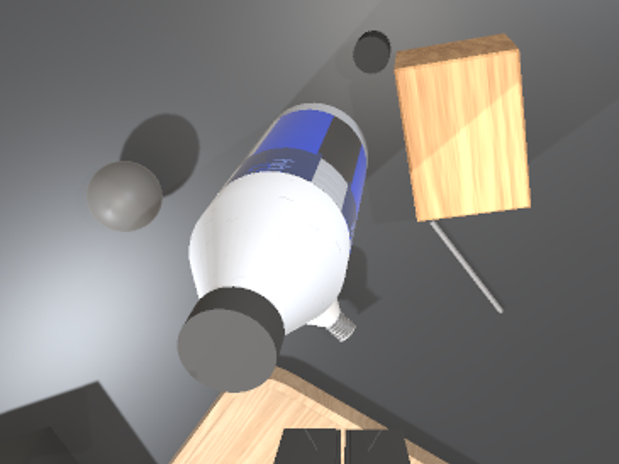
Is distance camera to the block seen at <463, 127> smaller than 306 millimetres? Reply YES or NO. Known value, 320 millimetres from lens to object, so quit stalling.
NO
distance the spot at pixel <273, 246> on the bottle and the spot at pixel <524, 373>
284 millimetres
